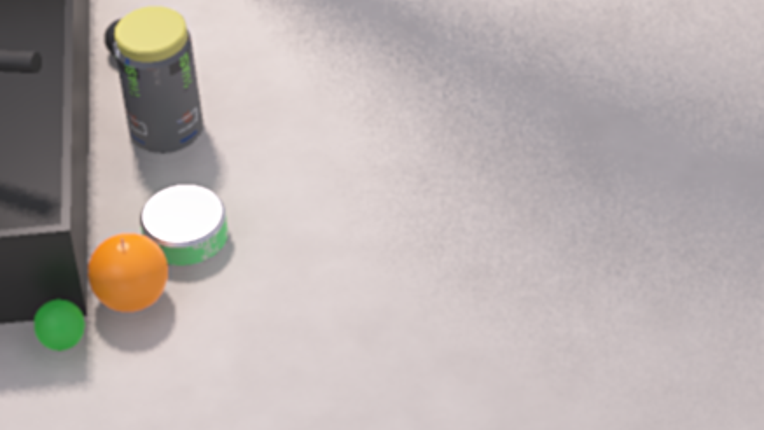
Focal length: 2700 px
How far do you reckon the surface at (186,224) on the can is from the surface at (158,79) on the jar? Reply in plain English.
My estimate is 0.15 m.

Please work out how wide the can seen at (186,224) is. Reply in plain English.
About 0.08 m.

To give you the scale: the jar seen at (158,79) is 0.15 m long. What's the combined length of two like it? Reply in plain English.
That would be 0.3 m.

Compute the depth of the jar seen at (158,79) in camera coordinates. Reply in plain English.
The camera is 2.66 m from the jar seen at (158,79).

